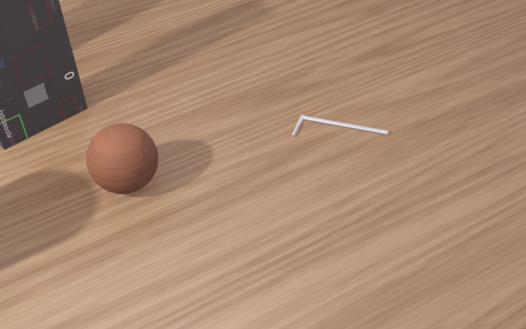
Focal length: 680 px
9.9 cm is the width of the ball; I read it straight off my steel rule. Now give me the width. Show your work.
Real span = 9.9 cm (from the question)
No estimate is needed, so the answer is 9.9 cm.
